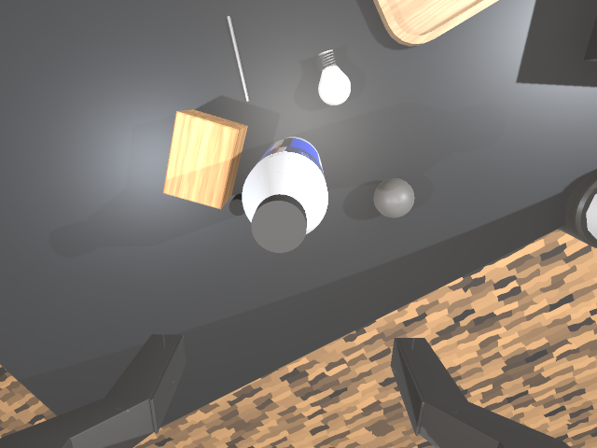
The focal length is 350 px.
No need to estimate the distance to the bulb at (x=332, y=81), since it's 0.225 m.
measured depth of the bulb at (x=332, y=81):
0.225 m
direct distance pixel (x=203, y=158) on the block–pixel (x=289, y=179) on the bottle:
0.095 m
